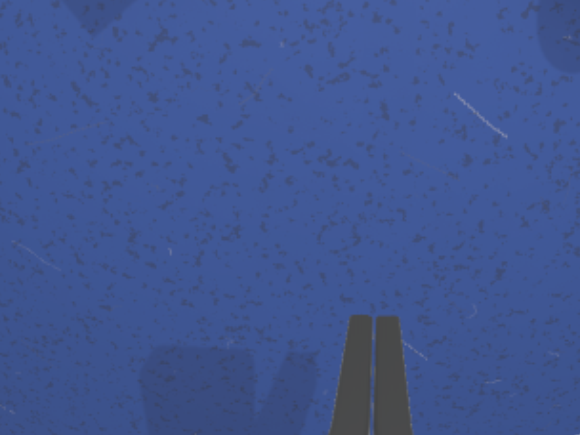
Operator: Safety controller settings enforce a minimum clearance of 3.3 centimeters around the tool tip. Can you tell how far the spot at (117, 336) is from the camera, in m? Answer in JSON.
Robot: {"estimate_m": 0.258}
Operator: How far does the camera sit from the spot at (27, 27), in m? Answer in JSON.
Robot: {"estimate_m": 0.184}
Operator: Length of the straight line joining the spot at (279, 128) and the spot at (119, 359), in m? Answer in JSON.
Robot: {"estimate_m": 0.137}
